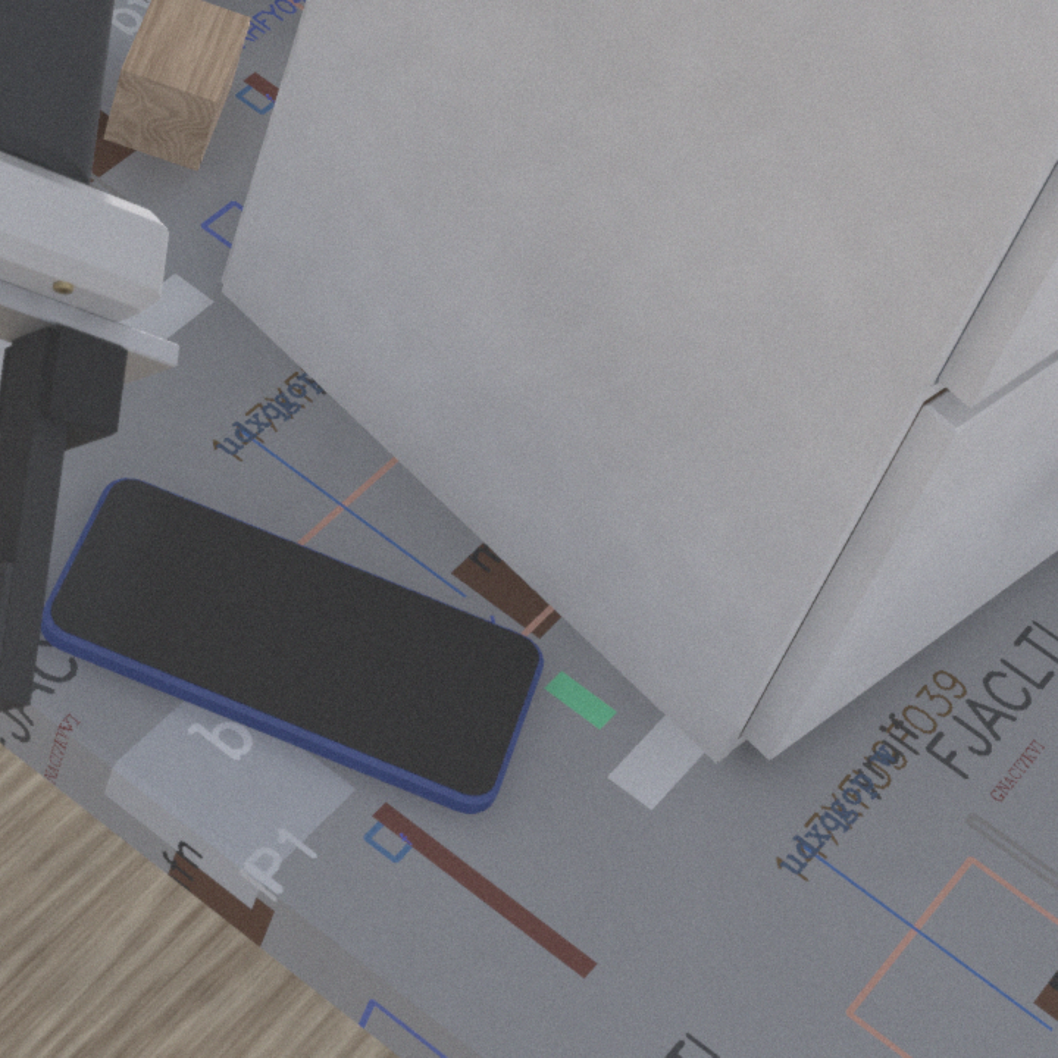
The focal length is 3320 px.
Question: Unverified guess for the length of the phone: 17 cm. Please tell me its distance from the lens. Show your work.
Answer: Real size ~ 14.6 cm
Edges: (71, 552), (517, 734)
Size in the image = sqrt((517 - 71)**2 + (734 - 552)**2) = 482 px
Distance = focal length * real size / size in the image = 3320 * 14.6 / 482 = 100.6 cm
